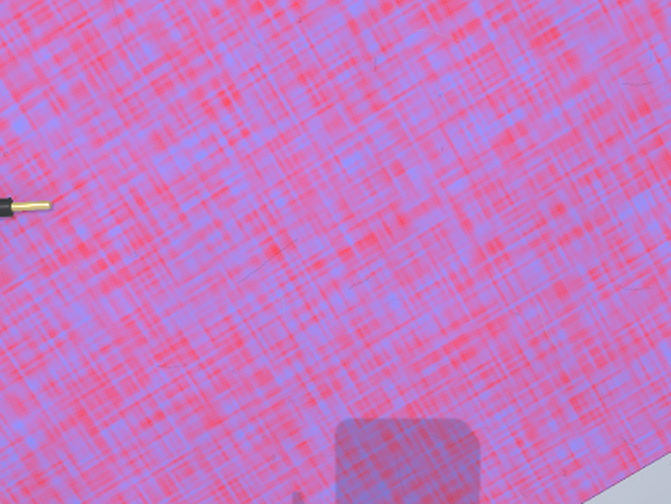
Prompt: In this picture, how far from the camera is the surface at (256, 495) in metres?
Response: It's 0.44m away.

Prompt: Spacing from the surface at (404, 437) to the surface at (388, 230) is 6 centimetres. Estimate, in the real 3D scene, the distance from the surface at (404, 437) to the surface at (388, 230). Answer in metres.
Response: I get 0.06m.

